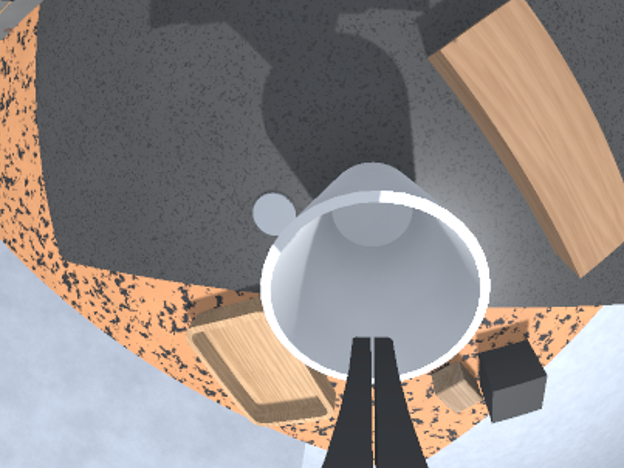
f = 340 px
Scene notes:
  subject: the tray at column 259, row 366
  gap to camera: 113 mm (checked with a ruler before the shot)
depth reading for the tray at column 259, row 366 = 113 mm
